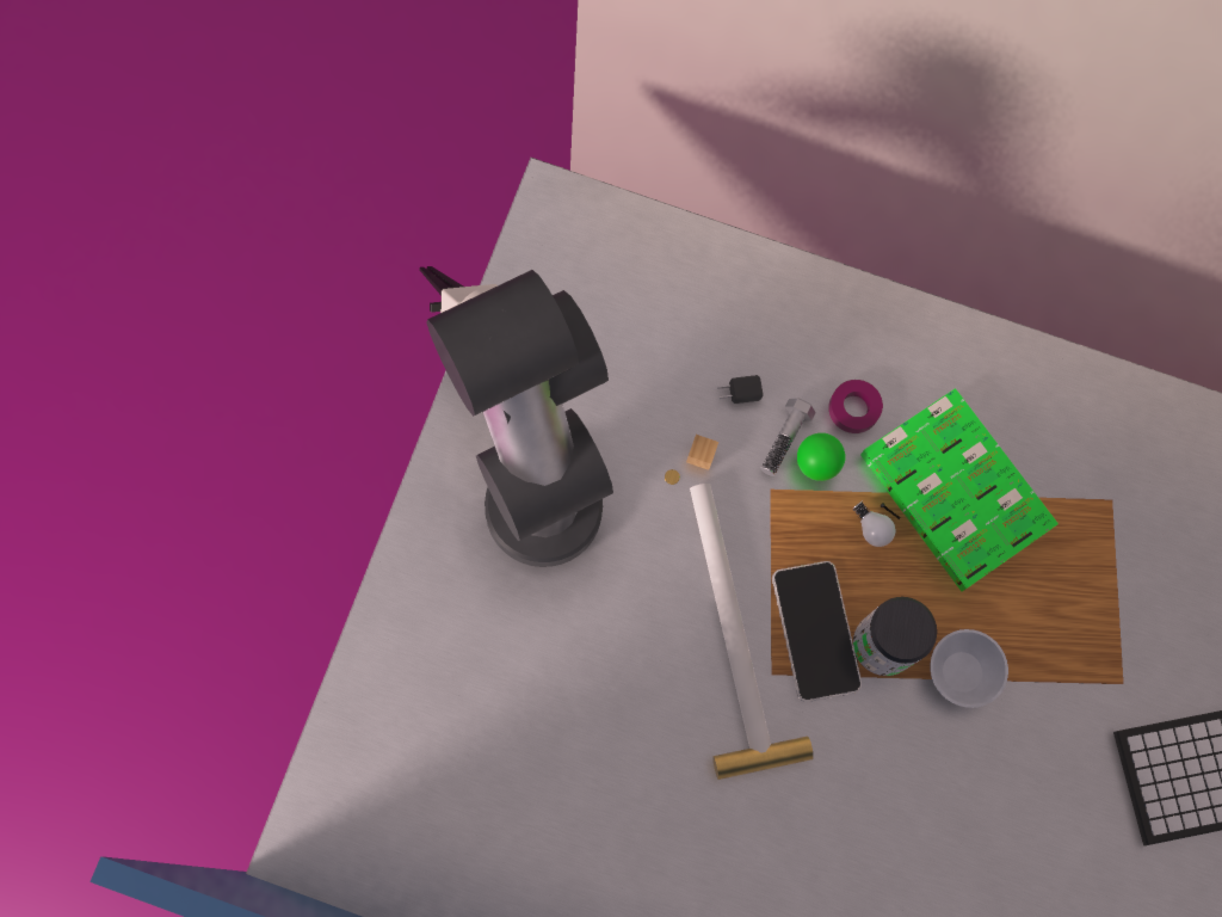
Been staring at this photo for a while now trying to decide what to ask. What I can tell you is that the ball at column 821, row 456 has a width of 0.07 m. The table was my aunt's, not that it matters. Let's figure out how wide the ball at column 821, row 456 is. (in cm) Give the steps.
Real size ≈ 7.0 cm, as given
So the width is 7.0 cm.
